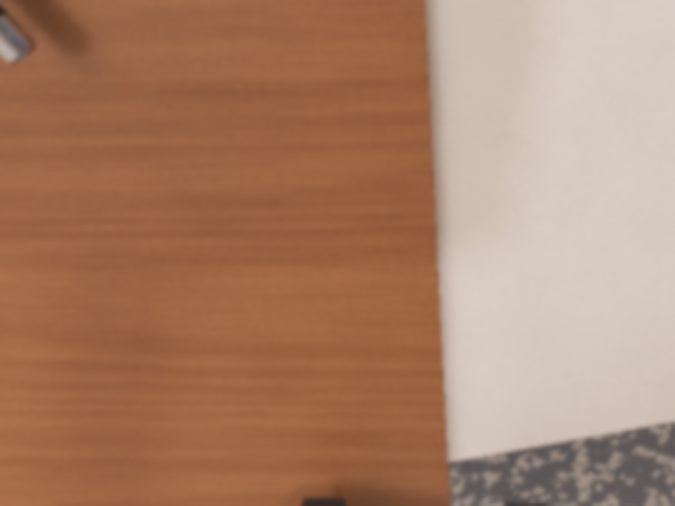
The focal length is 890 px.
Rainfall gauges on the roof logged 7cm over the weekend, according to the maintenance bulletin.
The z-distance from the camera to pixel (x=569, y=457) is 53cm.
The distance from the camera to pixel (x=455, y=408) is 12cm.
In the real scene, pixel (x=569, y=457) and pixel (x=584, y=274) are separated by 46cm, point to point.
